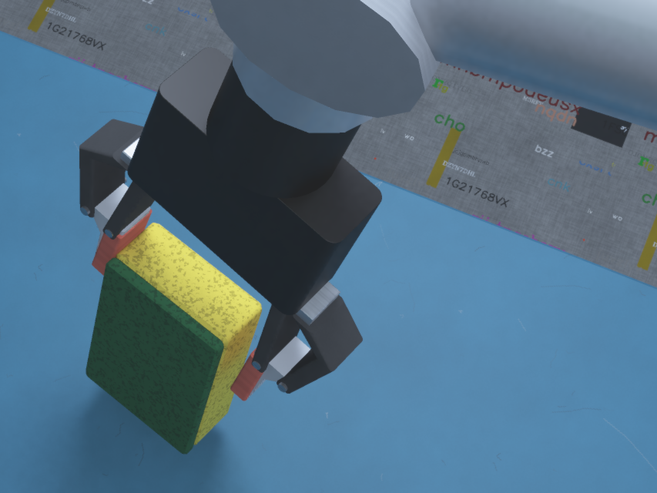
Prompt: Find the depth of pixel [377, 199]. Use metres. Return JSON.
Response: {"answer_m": 0.683}

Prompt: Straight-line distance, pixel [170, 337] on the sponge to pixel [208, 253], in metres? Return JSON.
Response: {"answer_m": 0.138}

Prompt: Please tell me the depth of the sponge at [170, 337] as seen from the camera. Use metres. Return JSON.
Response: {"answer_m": 0.788}

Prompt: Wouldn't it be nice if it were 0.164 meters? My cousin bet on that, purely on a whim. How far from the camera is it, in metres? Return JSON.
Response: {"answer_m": 0.788}

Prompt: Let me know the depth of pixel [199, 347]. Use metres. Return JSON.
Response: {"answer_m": 0.777}

